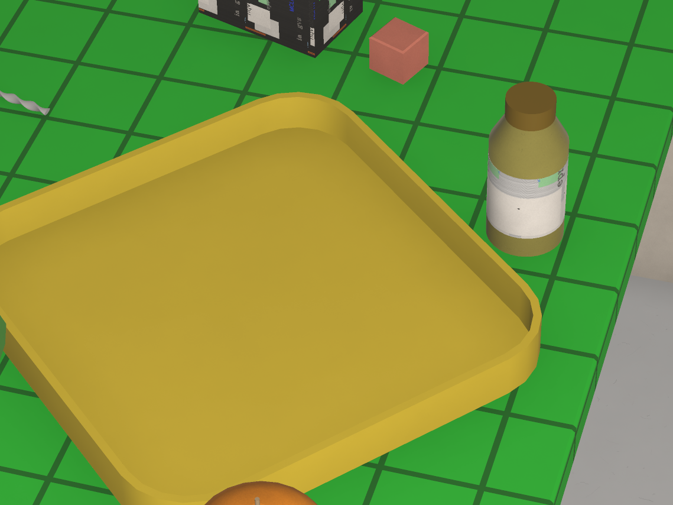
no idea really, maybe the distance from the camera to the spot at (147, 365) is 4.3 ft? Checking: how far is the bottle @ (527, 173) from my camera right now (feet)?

~4.8 ft.

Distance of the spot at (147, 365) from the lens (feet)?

~4.8 ft.

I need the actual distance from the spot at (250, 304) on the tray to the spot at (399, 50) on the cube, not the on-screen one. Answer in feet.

~0.8 ft.

